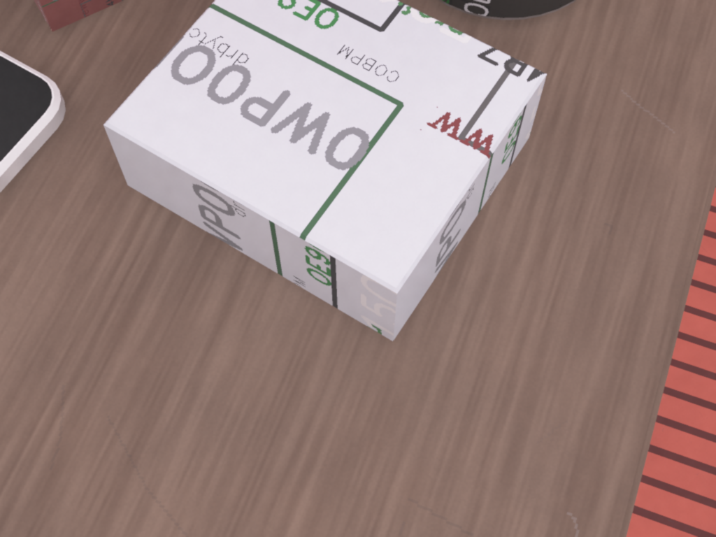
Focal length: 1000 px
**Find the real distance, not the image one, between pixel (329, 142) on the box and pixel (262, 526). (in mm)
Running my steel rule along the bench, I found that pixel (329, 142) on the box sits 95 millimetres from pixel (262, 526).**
95

